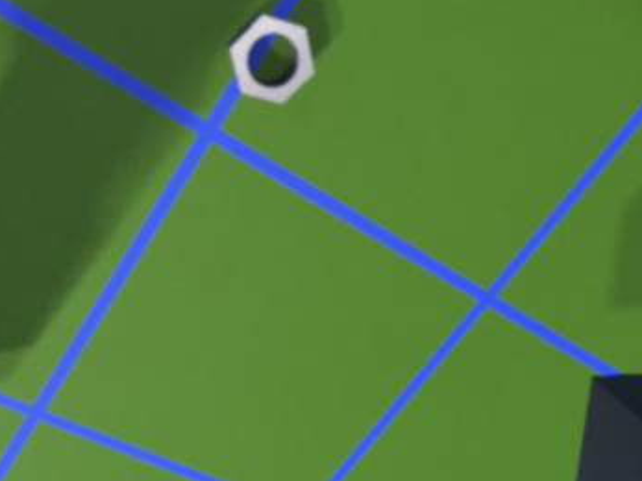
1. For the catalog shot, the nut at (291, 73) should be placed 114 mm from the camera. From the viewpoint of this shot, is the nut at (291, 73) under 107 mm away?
yes
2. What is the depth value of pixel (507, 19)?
The depth is 97 mm.
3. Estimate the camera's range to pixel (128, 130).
Approximately 91 mm.
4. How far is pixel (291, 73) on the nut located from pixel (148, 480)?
Straight line: 73 mm.
